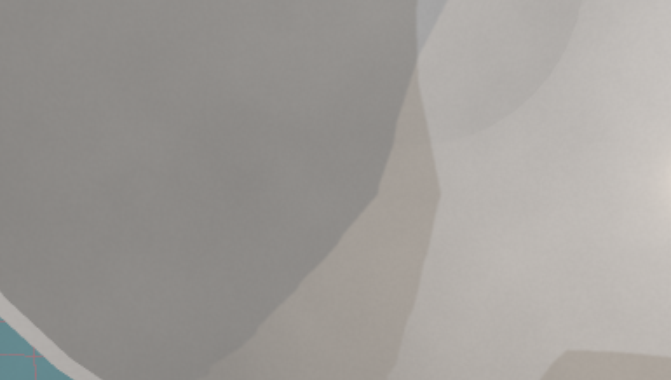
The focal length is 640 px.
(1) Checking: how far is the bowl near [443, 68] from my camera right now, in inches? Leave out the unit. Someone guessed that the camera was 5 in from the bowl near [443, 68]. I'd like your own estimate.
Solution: 5.3
